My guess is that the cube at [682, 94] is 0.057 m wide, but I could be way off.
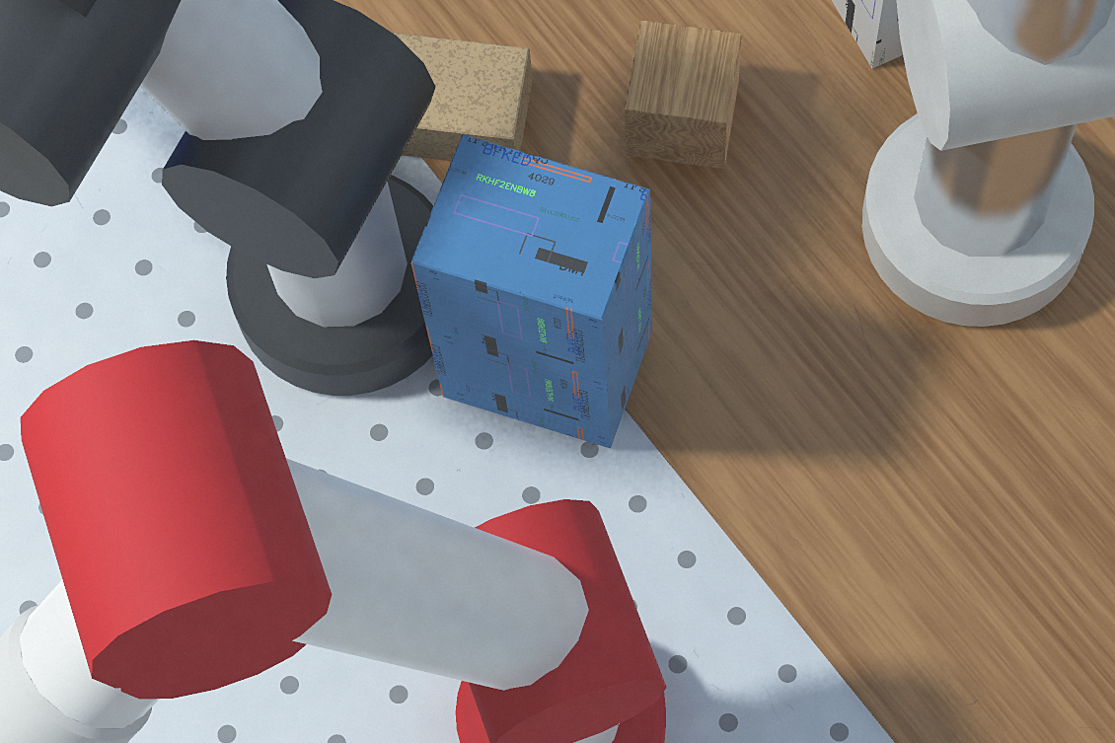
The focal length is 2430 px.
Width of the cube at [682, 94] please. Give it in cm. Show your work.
Distance from the camera ≈ 119.7 cm
Edge pixels: (629, 86), (734, 101)
Size in pixels = √((734 − 629)² + (101 − 86)²) = 106 px
Actual size = distance from the camera × size in pixels ÷ focal length = 119.7 × 106 ÷ 2430 = 5.2 cm
